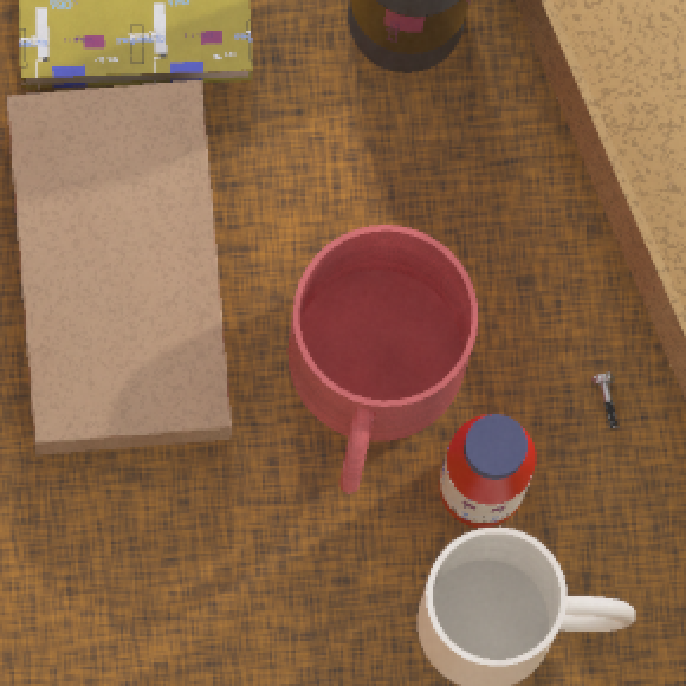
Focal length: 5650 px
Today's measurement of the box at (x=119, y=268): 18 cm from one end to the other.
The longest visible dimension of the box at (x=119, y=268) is 18 cm.
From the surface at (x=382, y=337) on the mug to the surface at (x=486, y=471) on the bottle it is 15 cm.
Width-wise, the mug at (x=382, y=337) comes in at 10 cm.
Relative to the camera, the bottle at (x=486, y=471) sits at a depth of 268 cm.
